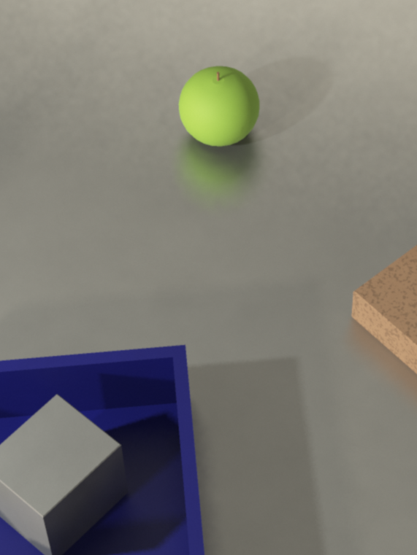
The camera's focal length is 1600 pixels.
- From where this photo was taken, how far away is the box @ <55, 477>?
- 1.27 m
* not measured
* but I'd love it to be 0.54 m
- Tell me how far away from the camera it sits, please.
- 1.27 m
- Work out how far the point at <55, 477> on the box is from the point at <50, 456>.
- 0.02 m
